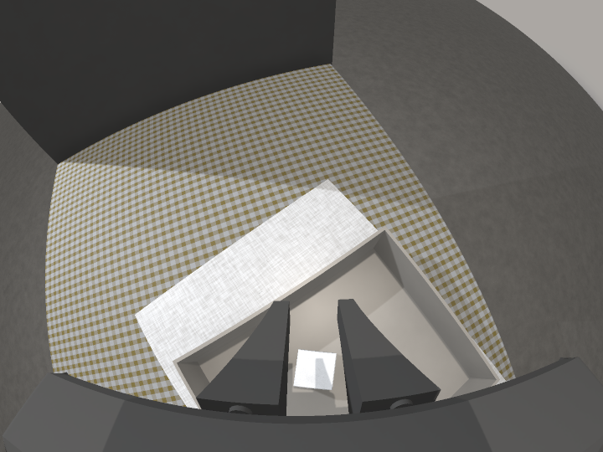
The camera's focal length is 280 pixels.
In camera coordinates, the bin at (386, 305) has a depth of 29cm.
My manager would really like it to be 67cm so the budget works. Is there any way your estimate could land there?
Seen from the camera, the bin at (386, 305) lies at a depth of 29cm.
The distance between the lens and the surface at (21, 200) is 137cm.
